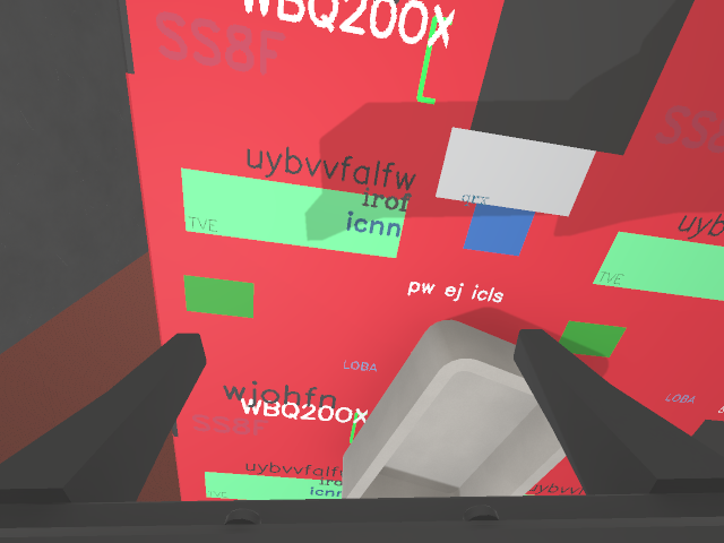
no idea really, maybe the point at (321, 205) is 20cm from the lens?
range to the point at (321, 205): 14.2cm
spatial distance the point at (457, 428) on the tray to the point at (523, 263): 10.6cm
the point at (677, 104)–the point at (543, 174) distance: 5.2cm
